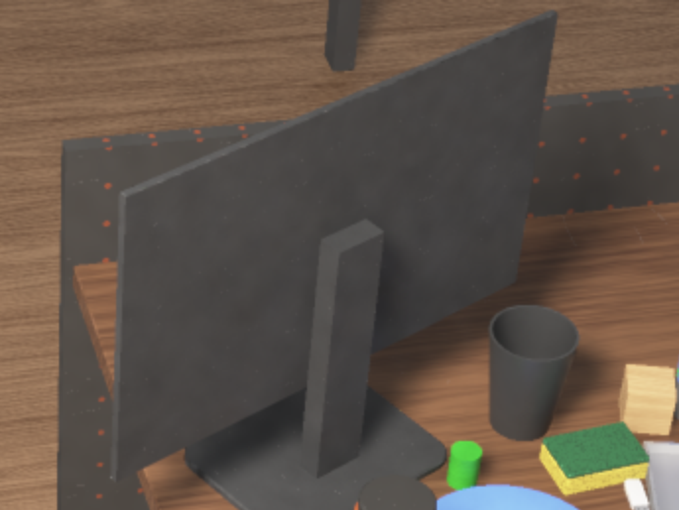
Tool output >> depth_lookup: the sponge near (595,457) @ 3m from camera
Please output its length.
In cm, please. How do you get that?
Depth = 300.0 cm (from the question)
Endpoints: (546, 468), (642, 447)
Apparent span = sqrt((642 - 546)^2 + (468 - 447)^2) = 98 px
Focal length ≈ 2600 px
Actual span = depth * apparent span / focal length = 300.0 * 98 / 2600 = 11.3 cm
